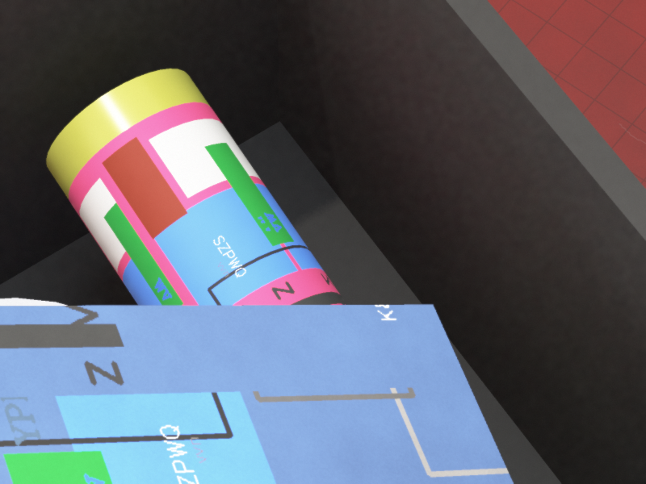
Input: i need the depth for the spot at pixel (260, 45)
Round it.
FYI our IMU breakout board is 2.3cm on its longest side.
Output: 100cm
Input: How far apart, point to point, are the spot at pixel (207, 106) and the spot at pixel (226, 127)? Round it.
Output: 13cm
